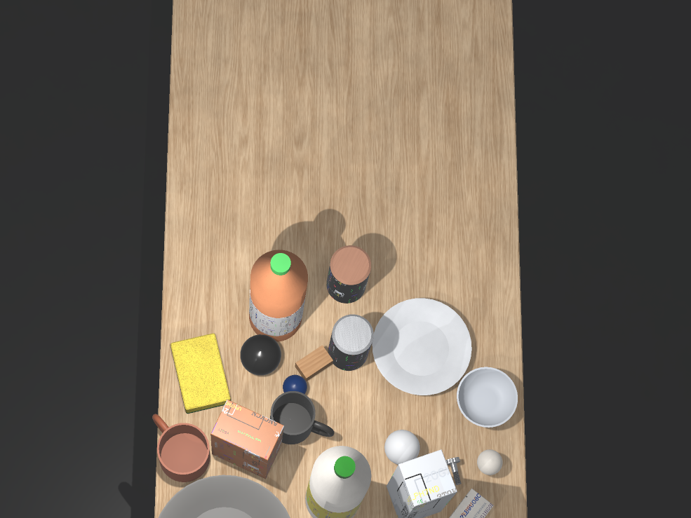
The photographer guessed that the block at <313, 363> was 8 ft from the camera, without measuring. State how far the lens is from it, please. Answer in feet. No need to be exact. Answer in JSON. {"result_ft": 9}
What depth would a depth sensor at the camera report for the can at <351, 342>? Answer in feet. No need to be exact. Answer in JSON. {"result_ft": 9}
